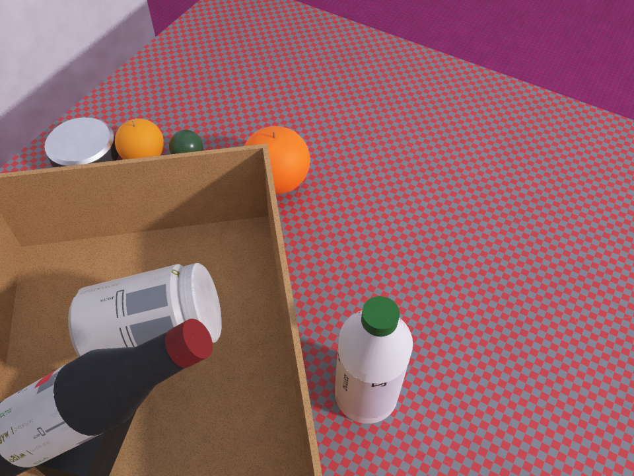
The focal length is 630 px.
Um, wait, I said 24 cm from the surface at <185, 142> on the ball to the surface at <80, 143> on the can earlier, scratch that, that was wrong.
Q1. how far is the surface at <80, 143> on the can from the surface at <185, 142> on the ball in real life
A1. 13.1 cm.

